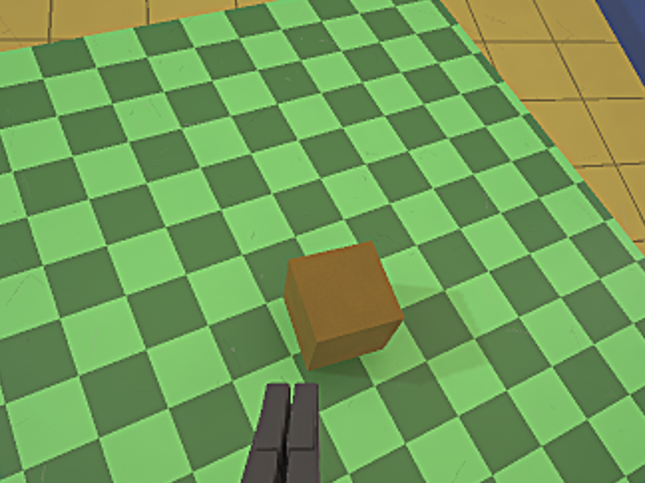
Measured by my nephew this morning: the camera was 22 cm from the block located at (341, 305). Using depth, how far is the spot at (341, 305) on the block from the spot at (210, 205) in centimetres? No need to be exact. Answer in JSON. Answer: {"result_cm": 11}
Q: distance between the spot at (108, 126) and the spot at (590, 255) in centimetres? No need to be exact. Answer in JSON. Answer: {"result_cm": 29}
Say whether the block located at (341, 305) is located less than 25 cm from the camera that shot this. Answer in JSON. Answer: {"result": true}
